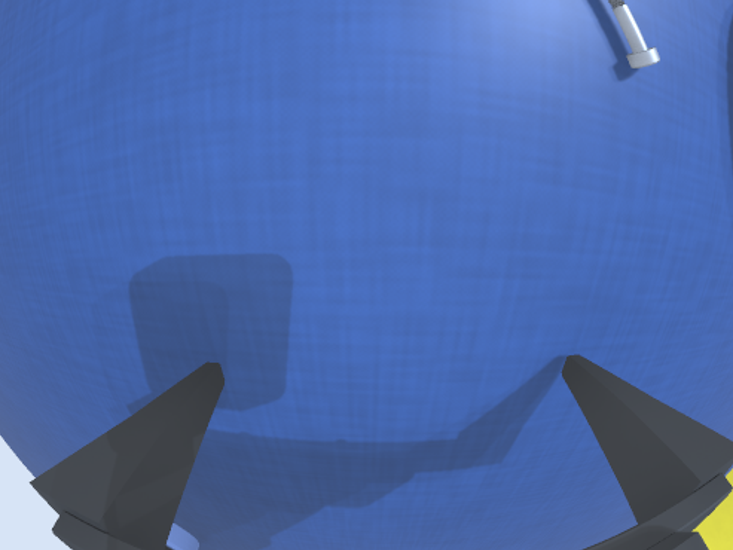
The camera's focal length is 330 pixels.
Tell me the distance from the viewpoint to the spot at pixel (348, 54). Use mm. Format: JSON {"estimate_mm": 61}
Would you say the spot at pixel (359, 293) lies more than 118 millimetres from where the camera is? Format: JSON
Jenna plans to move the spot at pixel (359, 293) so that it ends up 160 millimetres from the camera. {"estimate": false}
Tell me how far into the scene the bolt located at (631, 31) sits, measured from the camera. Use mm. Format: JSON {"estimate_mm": 46}
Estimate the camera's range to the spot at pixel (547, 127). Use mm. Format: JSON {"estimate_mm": 65}
